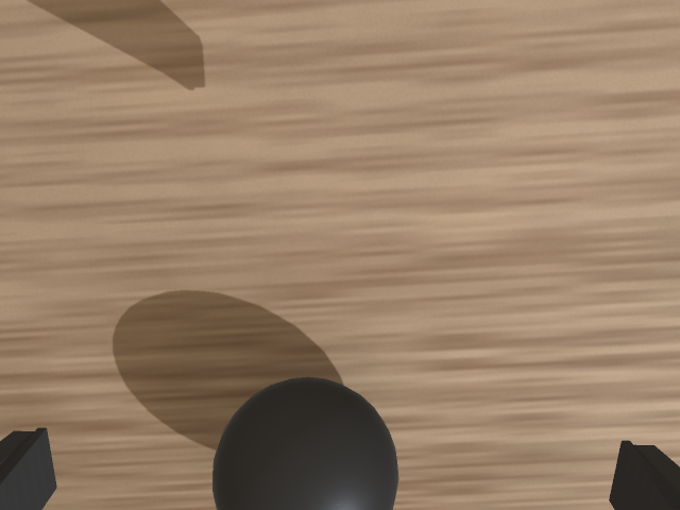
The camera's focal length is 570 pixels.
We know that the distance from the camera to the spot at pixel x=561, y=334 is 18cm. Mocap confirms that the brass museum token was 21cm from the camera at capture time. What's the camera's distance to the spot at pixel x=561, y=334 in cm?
18
